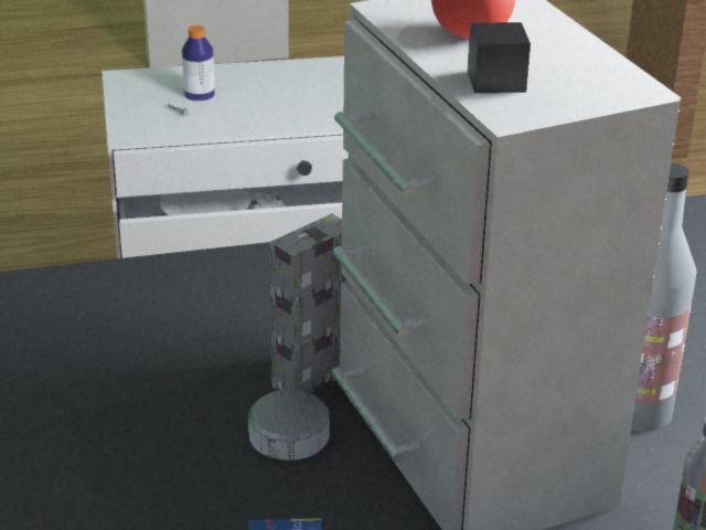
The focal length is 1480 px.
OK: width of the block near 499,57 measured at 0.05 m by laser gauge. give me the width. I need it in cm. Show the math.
Real span = 5.0 cm (as stated)
So the width is 5.0 cm.
